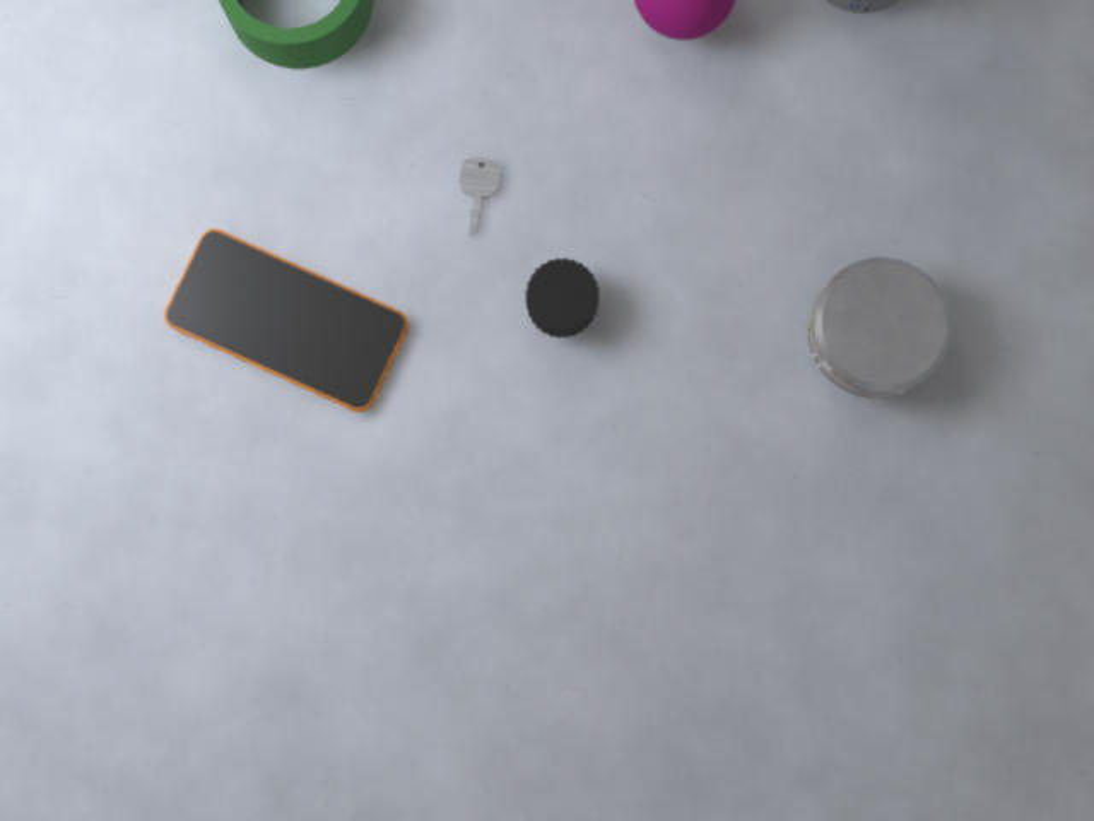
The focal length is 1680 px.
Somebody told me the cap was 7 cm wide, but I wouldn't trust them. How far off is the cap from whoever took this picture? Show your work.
Real size ≈ 4.4 cm
Opposite edges: (527, 298), (599, 298)
Size in the image = 599 − 527 = 72 px
Distance from the camera = focal length × real size ÷ size in the image = 1680 × 4.4 ÷ 72 = 102.7 cm
